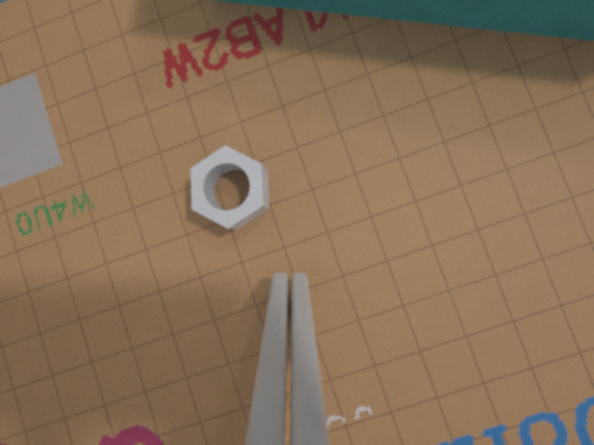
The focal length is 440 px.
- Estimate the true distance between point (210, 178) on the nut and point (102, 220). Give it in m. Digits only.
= 0.031
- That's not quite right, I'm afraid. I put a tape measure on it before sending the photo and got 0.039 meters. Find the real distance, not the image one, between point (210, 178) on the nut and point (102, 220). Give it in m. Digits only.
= 0.039
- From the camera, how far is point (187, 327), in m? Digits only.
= 0.133
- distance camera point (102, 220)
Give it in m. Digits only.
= 0.138
